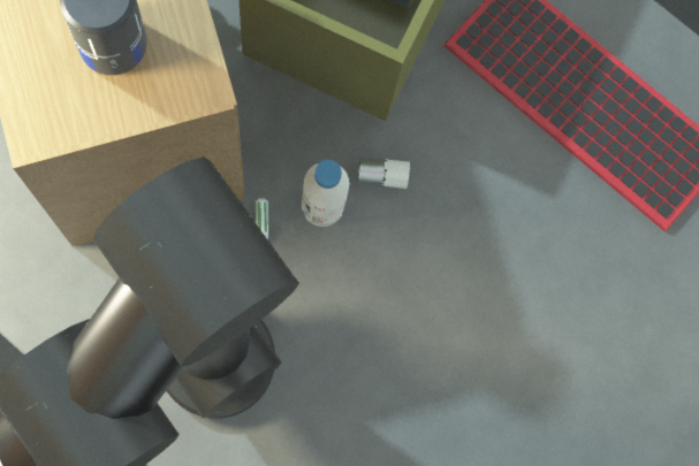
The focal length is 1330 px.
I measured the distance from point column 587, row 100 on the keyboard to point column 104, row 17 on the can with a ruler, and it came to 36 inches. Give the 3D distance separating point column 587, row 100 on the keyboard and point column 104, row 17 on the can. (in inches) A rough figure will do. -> I get 36 inches.
